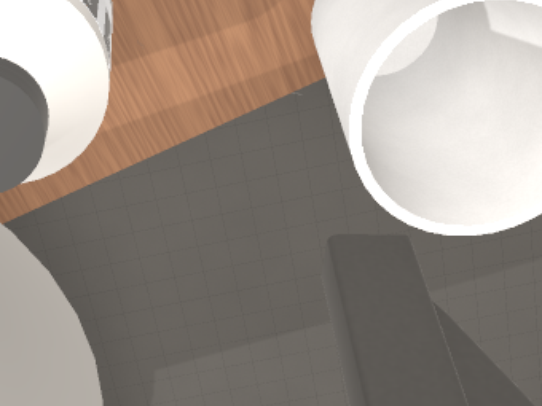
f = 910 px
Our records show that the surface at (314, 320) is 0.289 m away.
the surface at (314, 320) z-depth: 0.289 m.
